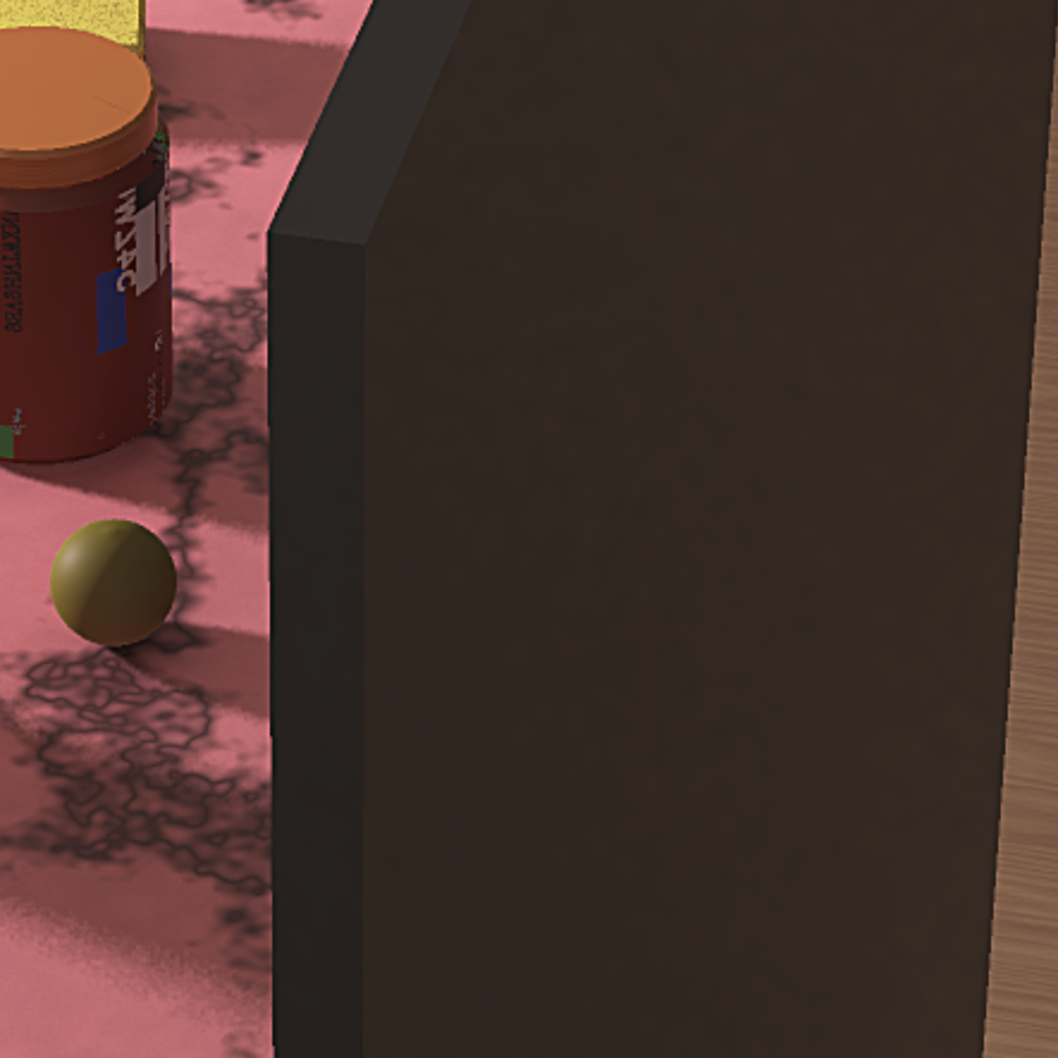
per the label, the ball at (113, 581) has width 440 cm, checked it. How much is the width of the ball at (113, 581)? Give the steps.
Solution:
440 cm can't be right, so I'll go by the picture.
Distance ≈ 207.7 cm
Edges: (51, 581), (175, 581)
Size in pixels = 175 - 51 = 124 px
Focal length ≈ 6680 px
Actual size = distance · size in pixels / focal length = 207.7 · 124 / 6680 = 3.9 cm
